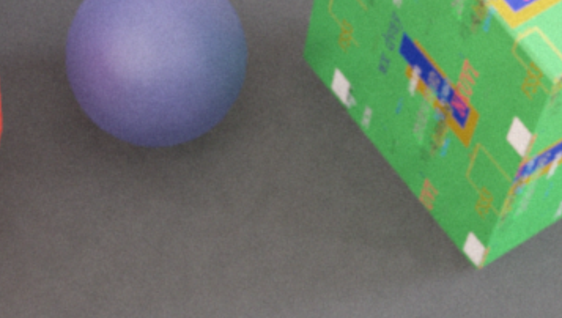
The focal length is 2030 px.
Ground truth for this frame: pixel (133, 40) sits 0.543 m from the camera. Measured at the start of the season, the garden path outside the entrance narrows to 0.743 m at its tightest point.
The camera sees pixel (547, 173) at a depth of 0.54 m.
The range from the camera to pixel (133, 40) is 0.543 m.
